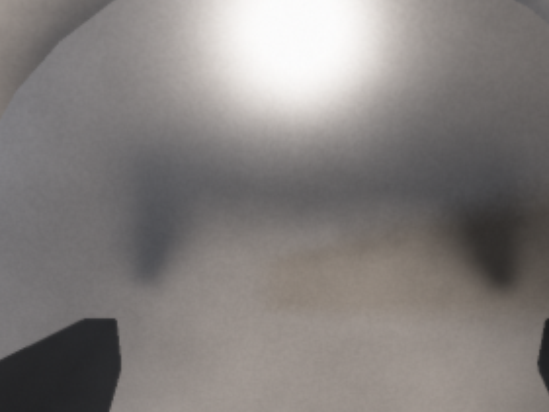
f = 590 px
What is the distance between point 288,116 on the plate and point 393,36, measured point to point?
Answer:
1 inch
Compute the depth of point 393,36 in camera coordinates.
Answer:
4.3 inches
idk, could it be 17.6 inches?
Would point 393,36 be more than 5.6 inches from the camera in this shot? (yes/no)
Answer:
no
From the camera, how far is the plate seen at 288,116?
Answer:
4.5 inches
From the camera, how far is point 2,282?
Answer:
5.1 inches
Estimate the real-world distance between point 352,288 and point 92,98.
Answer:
2.6 inches
